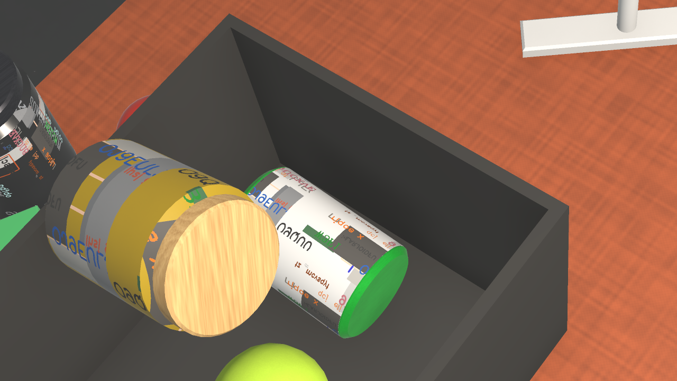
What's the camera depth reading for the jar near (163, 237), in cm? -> 65.6 cm
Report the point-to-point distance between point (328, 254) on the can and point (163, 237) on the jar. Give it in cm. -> 16.5 cm
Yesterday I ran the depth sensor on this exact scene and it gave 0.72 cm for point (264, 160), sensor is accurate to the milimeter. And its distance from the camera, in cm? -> That 0.72 cm doesn't fit this picture. I'd estimate 90.7 cm.
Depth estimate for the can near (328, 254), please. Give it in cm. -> 79.4 cm
